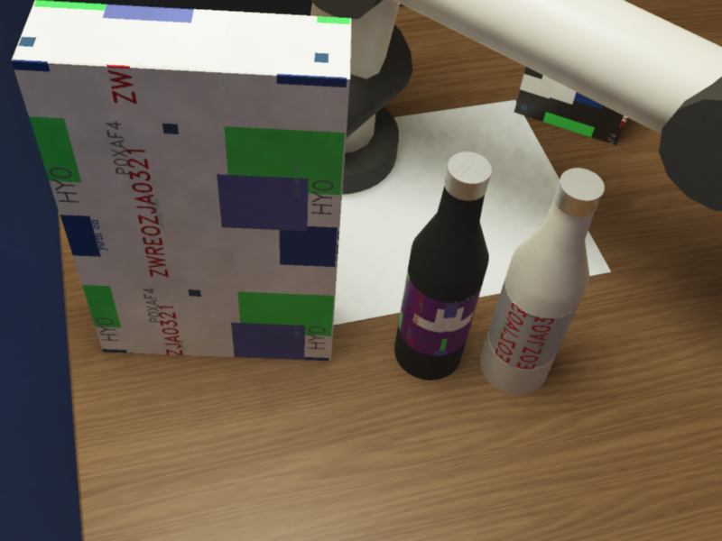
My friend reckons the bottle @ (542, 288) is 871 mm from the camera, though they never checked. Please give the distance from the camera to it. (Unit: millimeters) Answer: 643 mm
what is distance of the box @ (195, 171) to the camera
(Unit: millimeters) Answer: 577 mm
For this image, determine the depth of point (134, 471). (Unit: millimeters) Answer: 690 mm
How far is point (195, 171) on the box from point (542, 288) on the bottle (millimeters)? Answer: 263 mm
